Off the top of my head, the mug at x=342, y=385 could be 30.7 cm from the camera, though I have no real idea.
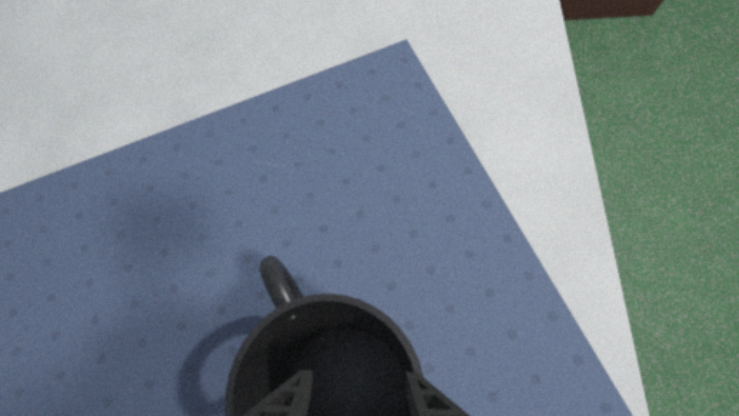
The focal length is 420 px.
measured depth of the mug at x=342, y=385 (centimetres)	23.8
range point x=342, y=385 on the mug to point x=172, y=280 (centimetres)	13.2
